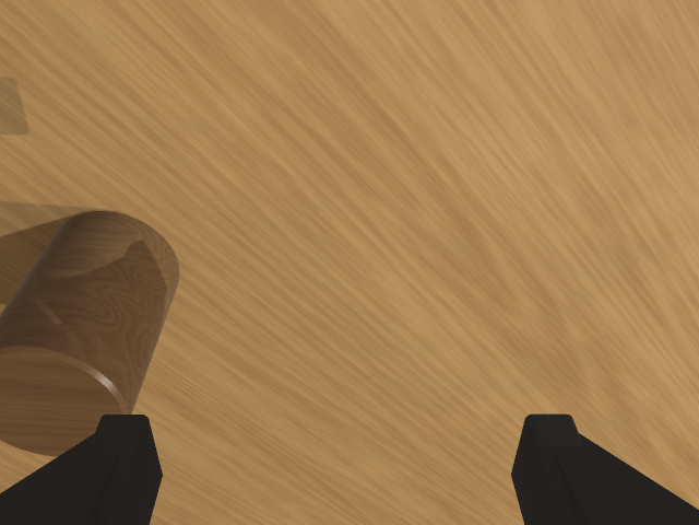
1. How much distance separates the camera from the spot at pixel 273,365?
10 inches
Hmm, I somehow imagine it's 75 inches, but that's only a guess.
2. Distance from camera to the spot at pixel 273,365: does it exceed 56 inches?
Nope
